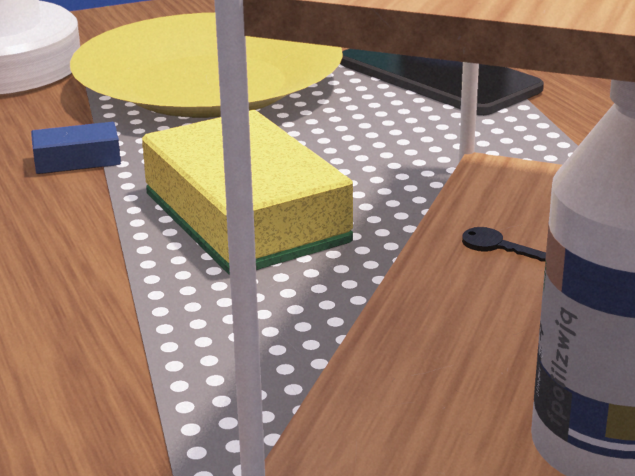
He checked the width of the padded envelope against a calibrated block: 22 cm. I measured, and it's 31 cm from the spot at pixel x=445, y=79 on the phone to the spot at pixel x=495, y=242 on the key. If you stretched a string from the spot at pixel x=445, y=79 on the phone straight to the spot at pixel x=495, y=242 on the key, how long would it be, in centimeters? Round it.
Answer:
31 cm
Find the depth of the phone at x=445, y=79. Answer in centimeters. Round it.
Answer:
103 cm
